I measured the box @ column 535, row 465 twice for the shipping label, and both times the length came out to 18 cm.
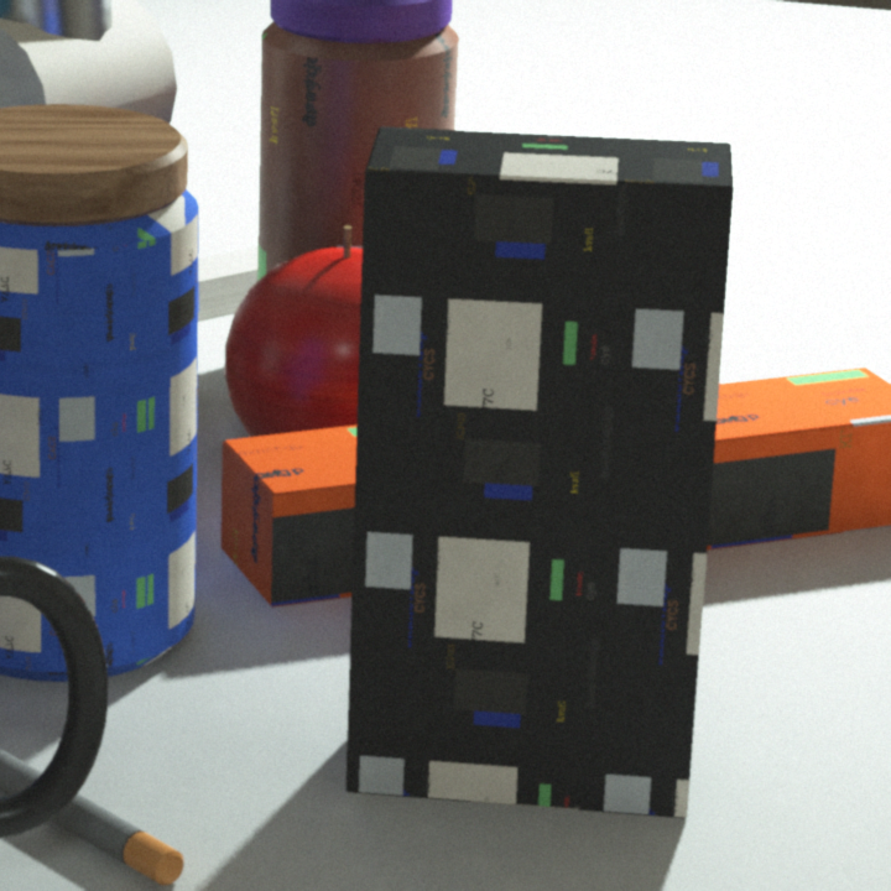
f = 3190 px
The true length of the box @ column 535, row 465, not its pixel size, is 18 cm.
